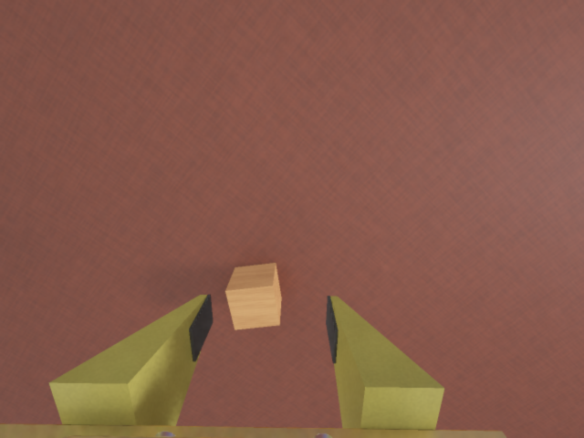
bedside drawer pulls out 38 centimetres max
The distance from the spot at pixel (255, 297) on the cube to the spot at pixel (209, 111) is 12 centimetres.
